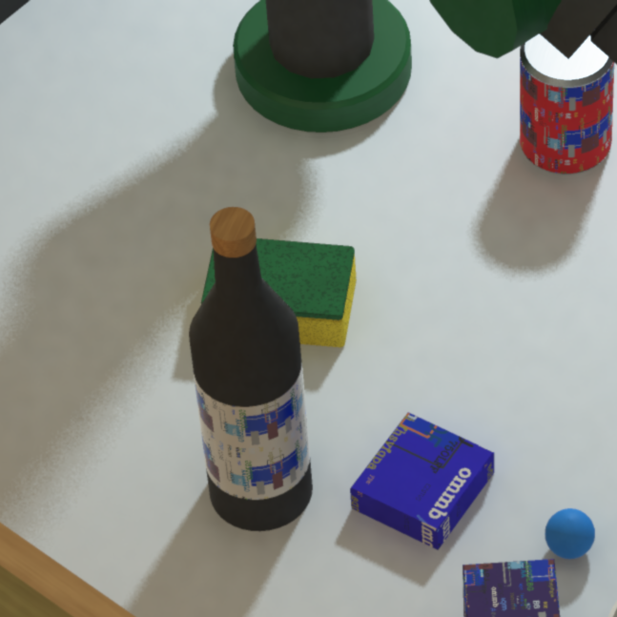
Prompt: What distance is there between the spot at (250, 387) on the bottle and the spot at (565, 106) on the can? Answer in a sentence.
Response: As the crow flies, the spot at (250, 387) on the bottle to the spot at (565, 106) on the can is 0.42 m.

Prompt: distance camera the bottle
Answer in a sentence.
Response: The bottle sits 2.22 m from the camera.

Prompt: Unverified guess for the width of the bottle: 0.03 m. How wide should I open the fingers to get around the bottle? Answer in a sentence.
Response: The true width of the bottle is 0.07 m.

